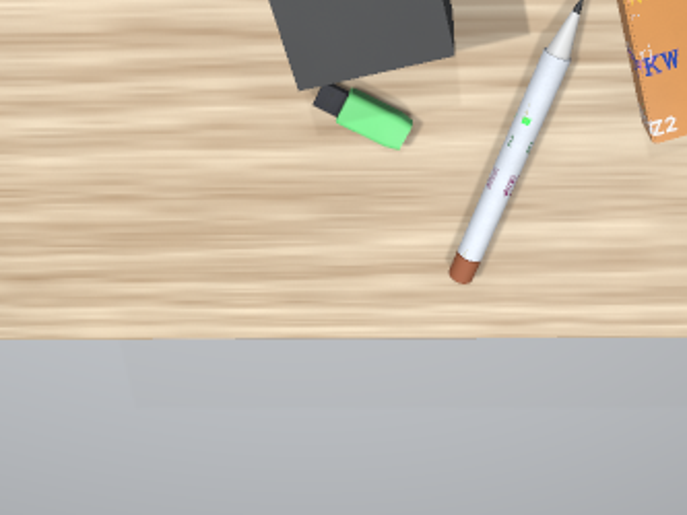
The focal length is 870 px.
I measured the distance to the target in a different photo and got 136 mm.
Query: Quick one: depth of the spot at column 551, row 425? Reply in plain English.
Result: Depth: 1437 mm.
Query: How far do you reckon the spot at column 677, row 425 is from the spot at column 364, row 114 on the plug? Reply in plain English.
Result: 1226 mm or so.
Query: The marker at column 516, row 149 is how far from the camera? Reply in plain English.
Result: I'd estimate 375 mm.
